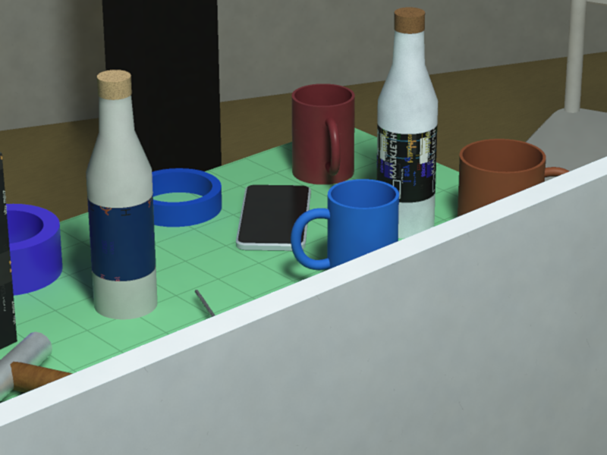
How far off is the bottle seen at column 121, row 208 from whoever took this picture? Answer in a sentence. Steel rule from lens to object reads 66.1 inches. The camera sees the bottle seen at column 121, row 208 at a depth of 66.1 inches.
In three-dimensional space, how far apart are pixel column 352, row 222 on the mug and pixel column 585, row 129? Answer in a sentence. Taking depth into account, pixel column 352, row 222 on the mug and pixel column 585, row 129 are 64 inches apart.
